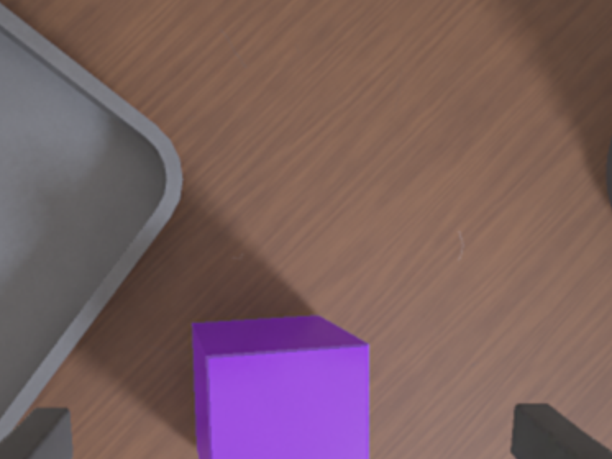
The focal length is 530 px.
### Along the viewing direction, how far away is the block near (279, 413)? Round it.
17 cm

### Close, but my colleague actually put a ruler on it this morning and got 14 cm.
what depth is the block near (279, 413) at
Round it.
14 cm

